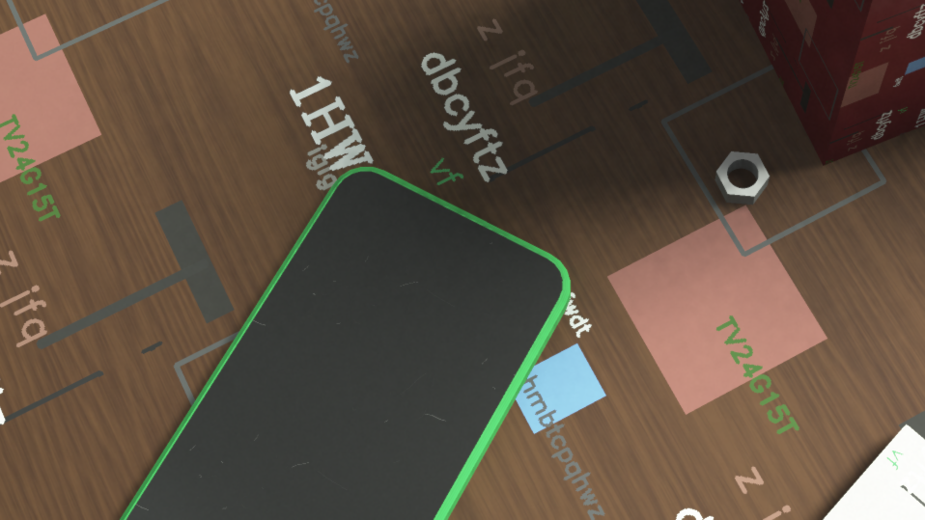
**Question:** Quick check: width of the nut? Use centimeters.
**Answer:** 1.4

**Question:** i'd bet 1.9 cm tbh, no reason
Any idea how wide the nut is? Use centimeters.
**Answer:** 1.4

